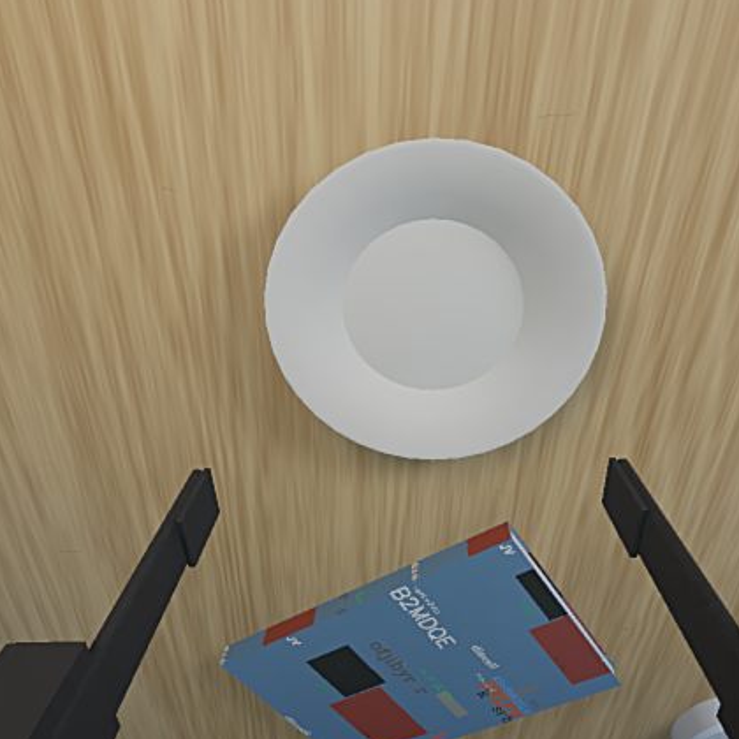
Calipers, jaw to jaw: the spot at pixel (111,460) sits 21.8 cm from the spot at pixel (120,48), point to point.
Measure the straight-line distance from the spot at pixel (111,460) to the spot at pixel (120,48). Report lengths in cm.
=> 21.8 cm
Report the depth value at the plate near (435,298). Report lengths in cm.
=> 25.6 cm
